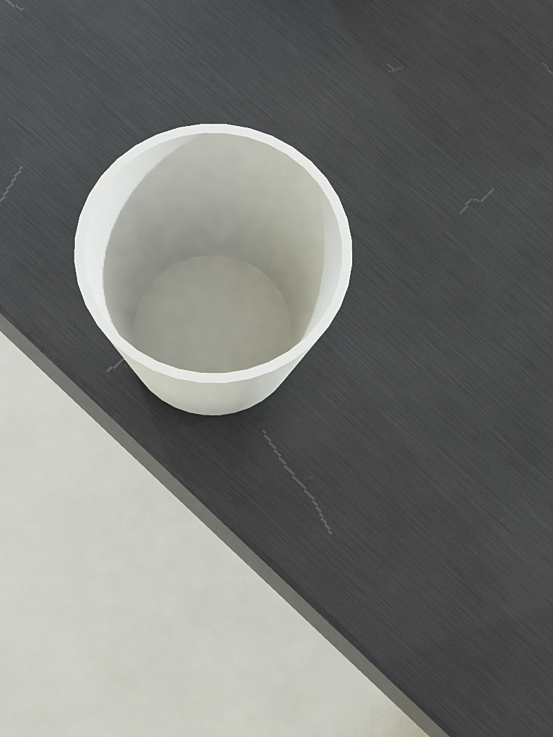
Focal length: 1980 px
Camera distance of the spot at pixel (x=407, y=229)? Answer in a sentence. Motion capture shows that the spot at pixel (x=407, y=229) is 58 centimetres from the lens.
The depth is 58 centimetres.

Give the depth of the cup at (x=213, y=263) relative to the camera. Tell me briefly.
57.1 centimetres.

